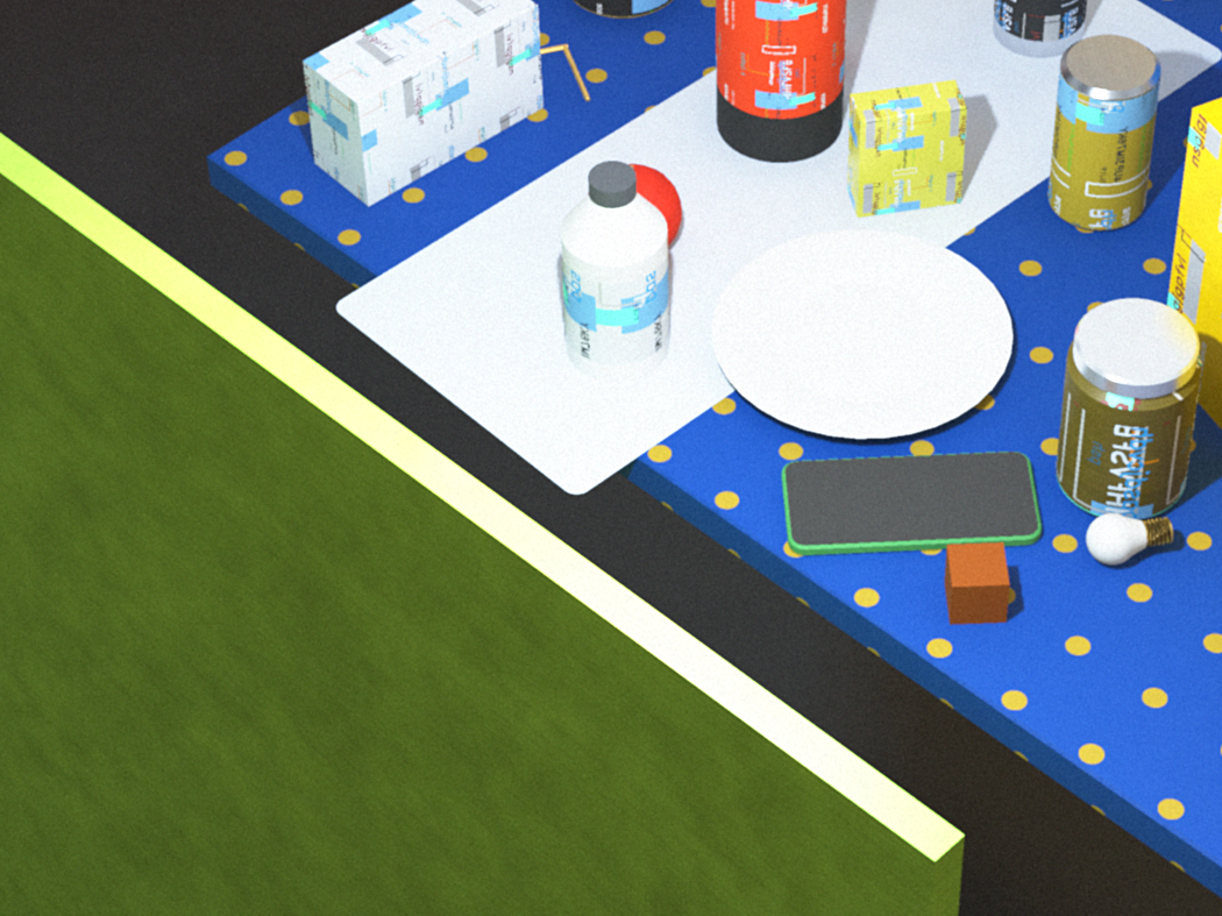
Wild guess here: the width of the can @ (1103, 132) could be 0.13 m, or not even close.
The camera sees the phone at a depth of 2.07 m.
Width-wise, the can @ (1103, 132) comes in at 0.06 m.
